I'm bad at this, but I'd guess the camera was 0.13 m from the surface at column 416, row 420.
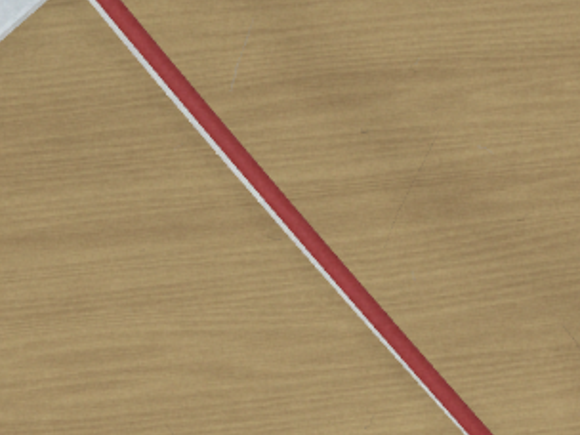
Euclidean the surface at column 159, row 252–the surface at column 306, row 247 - 0.21 m
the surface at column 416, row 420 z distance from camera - 1.67 m
